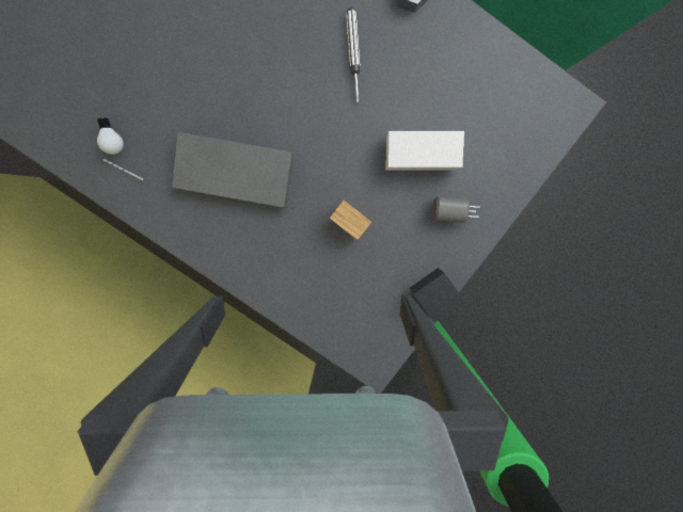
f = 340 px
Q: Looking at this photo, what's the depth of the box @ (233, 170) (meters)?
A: 0.455
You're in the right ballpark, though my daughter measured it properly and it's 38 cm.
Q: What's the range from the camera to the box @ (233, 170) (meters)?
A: 0.38
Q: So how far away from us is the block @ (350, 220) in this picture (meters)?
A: 0.364
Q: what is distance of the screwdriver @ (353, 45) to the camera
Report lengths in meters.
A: 0.364
